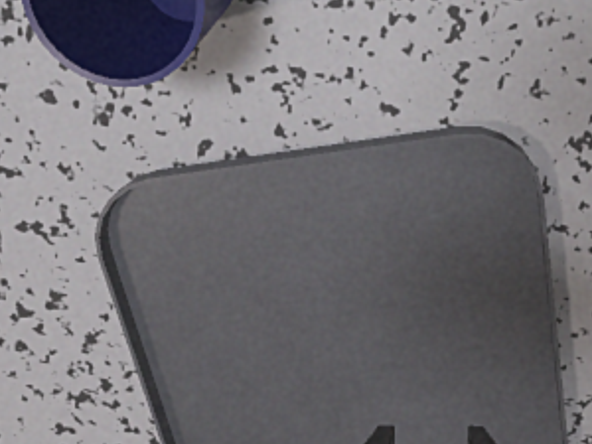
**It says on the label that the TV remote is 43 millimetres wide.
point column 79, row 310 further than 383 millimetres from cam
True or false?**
True

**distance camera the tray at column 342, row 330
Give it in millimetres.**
The distance between the lens and the tray at column 342, row 330 is 463 millimetres.

